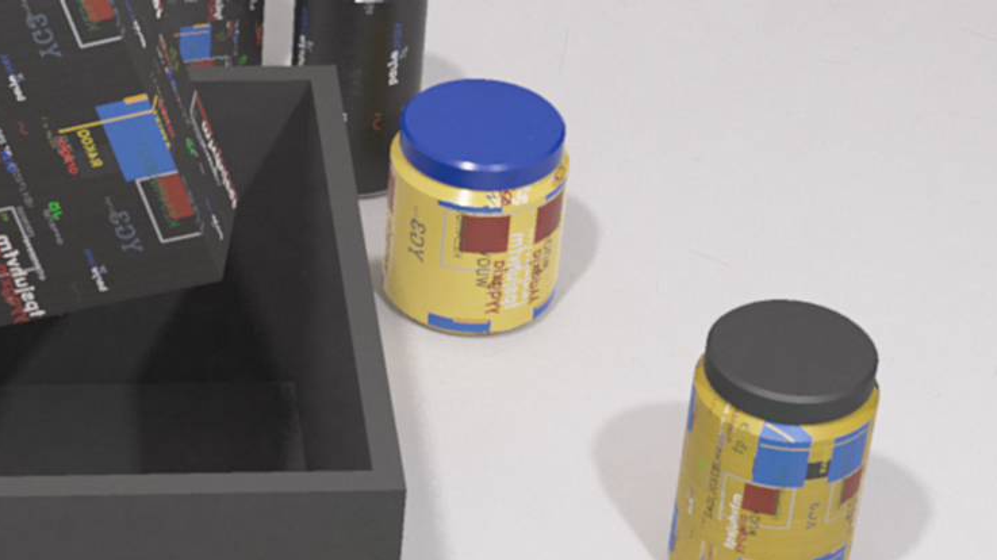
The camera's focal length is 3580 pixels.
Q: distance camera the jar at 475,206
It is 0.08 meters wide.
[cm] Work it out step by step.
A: Physical size ≈ 8.0 cm (your figure)
Endpoints: (387, 196), (563, 216)
Size in pixels = √((563 - 387)² + (216 - 196)²) = 177 px
Depth = focal length × physical size / size in pixels = 3580 × 8.0 / 177 = 161.8 cm
